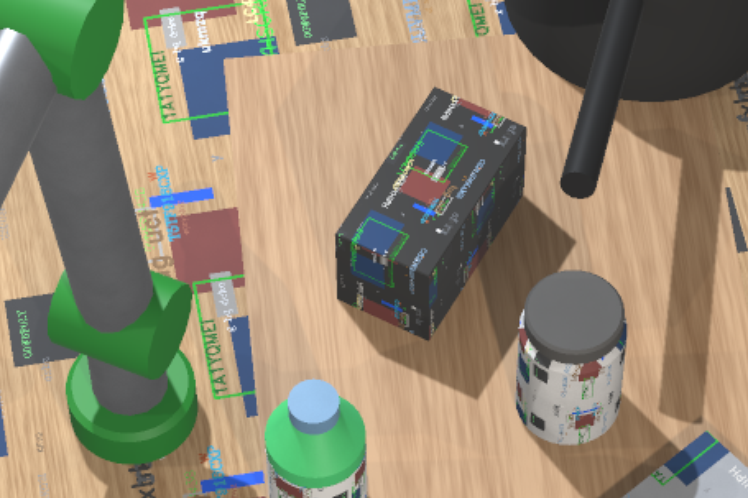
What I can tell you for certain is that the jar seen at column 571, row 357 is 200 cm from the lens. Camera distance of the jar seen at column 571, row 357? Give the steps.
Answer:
Distance = 200.0 cm (from the question)
Answer: 200.0 cm
